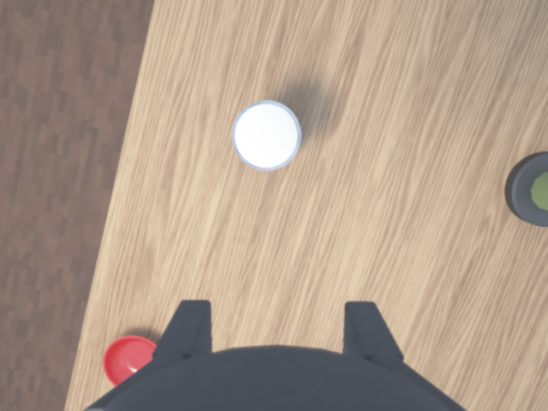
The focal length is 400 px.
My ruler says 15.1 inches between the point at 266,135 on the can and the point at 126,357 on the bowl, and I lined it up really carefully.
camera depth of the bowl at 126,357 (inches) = 22
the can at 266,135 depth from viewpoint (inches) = 14.9
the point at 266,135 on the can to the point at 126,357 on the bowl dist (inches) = 15.1
